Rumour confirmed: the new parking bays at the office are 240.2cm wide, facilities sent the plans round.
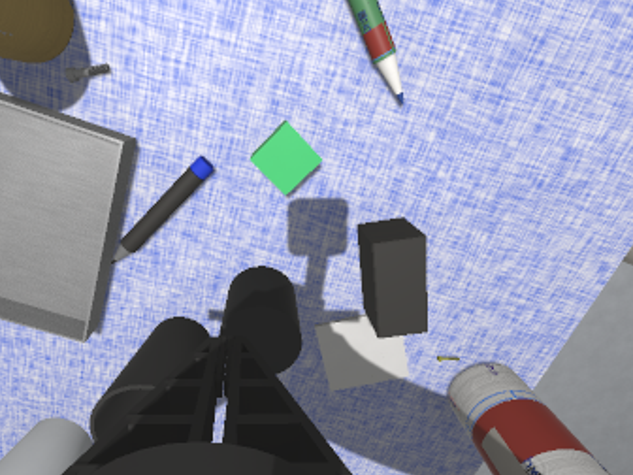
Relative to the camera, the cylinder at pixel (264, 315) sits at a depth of 24.3cm.
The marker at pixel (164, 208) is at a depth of 26cm.
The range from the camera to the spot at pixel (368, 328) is 33.2cm.
